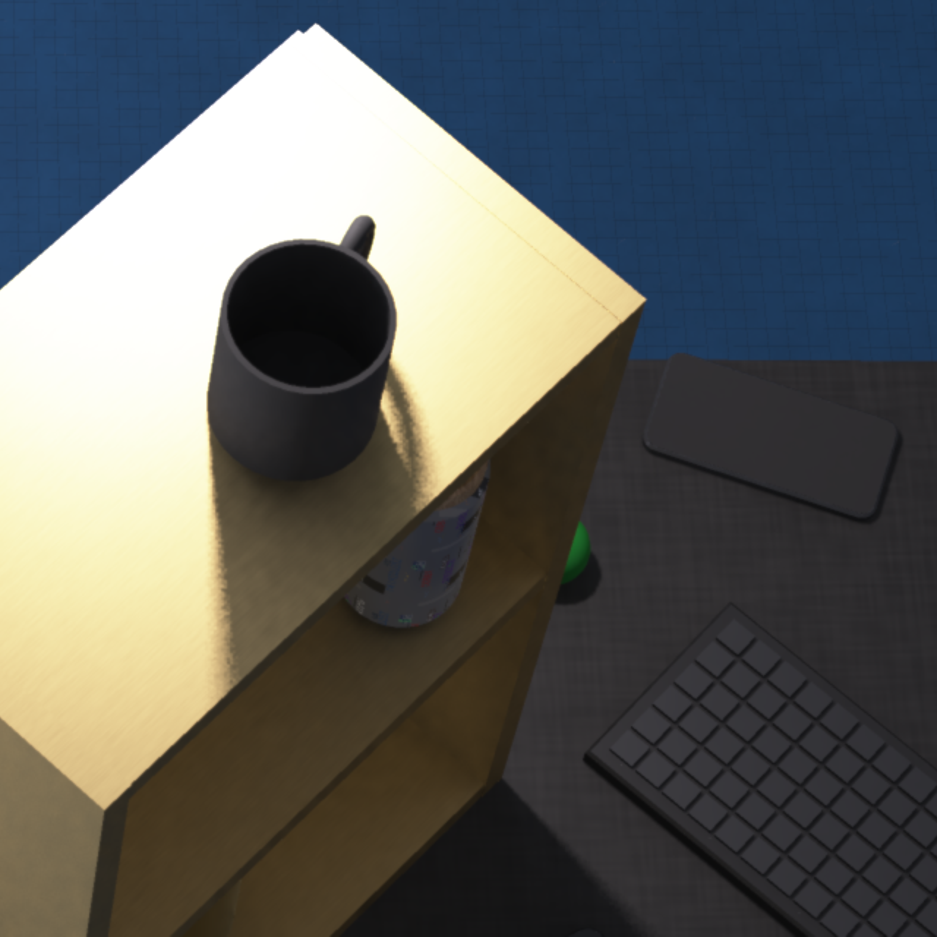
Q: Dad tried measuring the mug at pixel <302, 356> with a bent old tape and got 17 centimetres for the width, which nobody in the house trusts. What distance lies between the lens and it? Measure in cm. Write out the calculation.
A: Physical size ≈ 7.7 cm
Opposite edges: (217, 329), (389, 358)
Size in the image = sqrt((389 - 217)^2 + (358 - 329)^2) = 174 px
Focal length ≈ 5310 px
Depth = focal length * physical size / size in the image = 5310 * 7.7 / 174 = 235.0 cm
